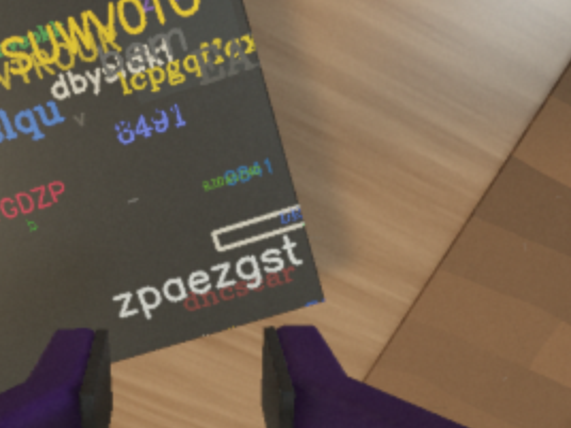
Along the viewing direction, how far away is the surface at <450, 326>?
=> 251 mm.
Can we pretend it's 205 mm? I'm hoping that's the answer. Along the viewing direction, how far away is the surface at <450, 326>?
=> 251 mm.
